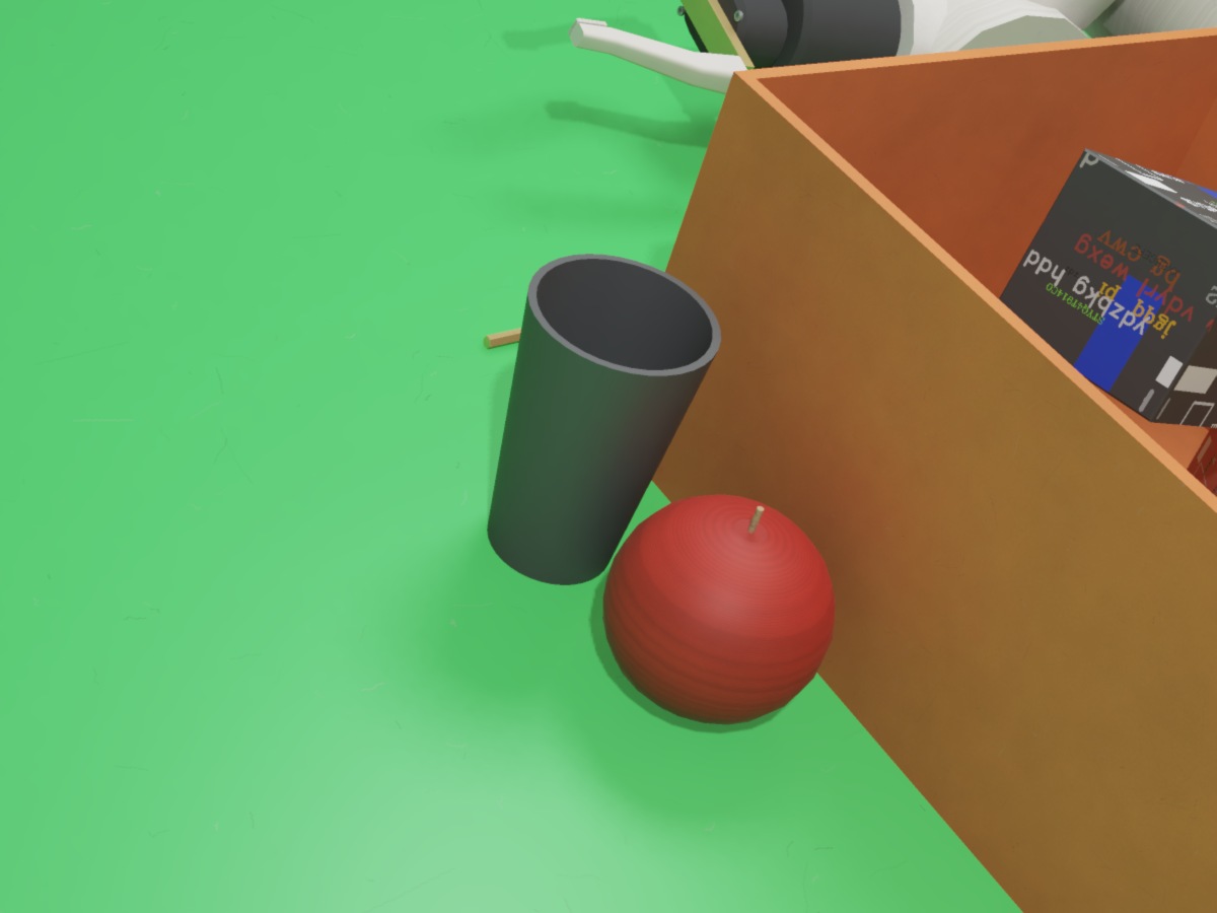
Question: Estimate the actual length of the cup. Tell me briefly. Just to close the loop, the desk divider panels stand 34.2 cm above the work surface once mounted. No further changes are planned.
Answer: Approximately 12.1 cm.

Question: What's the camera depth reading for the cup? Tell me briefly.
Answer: Close to 66.2 cm.

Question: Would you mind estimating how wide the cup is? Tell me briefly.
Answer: My estimate is 5.9 cm.

